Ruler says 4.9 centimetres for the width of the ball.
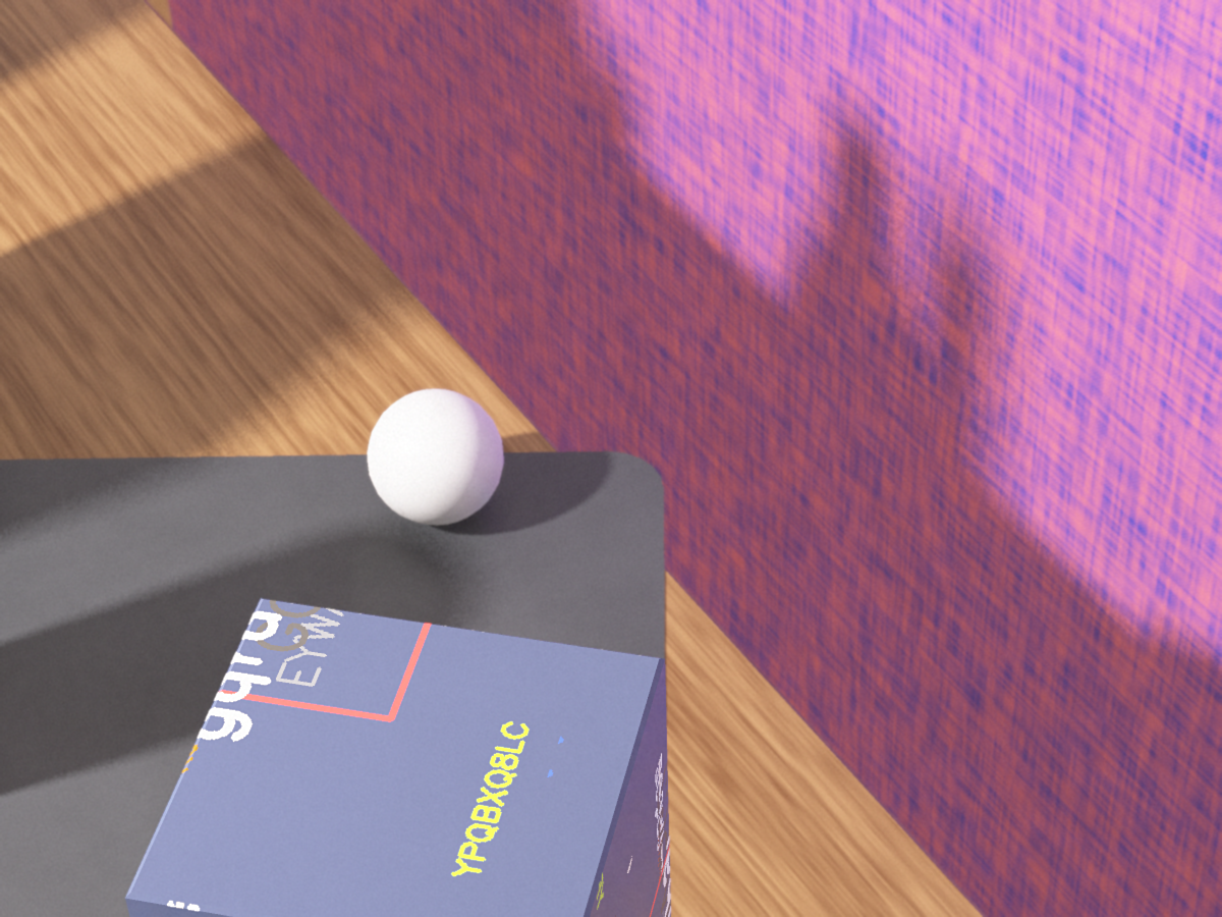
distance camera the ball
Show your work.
Real size = 4.9 cm (as stated)
Edges: (388, 409), (483, 504)
Apparent size = √((483 - 388)² + (504 - 409)²) = 134 px
Focal length ≈ 2650 px
Depth = focal length · real size / apparent size = 2650 · 4.9 / 134 = 96.9 cm
